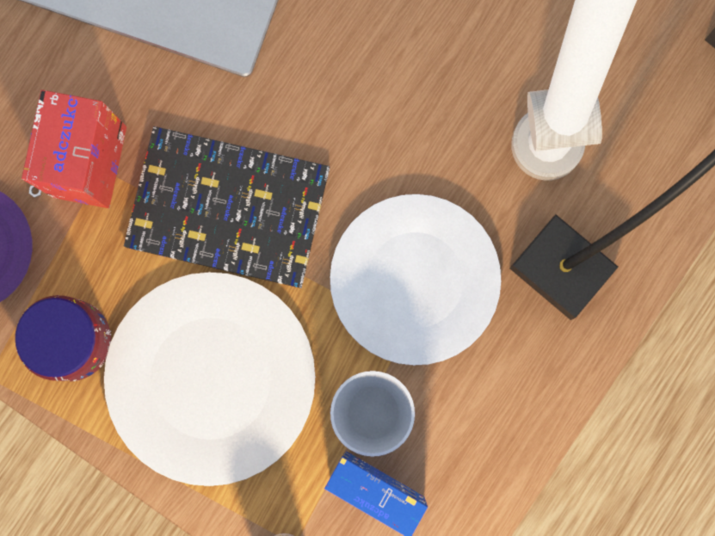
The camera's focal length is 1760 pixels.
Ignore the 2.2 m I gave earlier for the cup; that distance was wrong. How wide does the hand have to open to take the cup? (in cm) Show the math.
Distance ≈ 183.6 cm
Edge pixels: (330, 413), (414, 413)
Span in the image = 414 − 330 = 84 px
Actual span = distance × span in the image / focal length = 183.6 × 84 / 1760 = 8.8 cm
